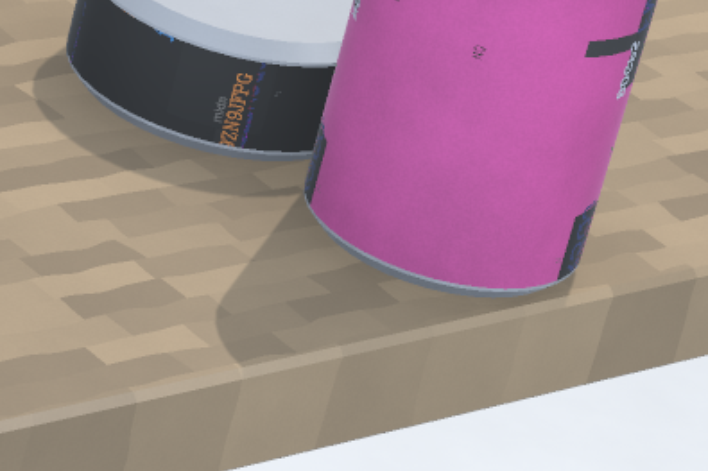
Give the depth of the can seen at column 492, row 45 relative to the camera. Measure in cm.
113.4 centimetres

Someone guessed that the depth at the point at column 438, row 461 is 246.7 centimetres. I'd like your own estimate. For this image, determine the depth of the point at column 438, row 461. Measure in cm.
262.9 centimetres

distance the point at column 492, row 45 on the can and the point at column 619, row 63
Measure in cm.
3.7 centimetres

